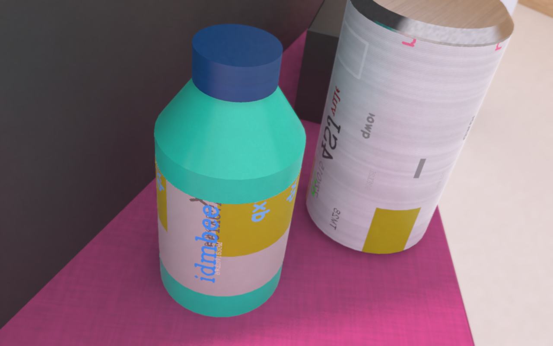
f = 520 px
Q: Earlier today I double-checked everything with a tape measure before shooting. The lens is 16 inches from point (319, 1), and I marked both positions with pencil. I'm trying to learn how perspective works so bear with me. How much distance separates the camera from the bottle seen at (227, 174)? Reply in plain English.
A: The depth is 6.1 inches.
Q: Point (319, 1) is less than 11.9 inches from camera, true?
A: nope
